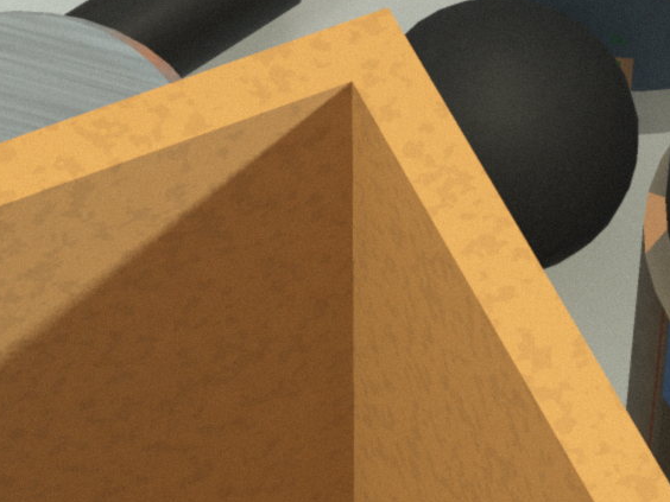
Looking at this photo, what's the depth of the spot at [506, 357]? The spot at [506, 357] sits 601 mm from the camera.
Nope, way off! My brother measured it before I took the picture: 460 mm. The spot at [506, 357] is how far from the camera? Measured from the camera, the spot at [506, 357] is 460 mm away.
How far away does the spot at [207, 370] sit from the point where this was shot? The depth of the spot at [207, 370] is 518 mm.
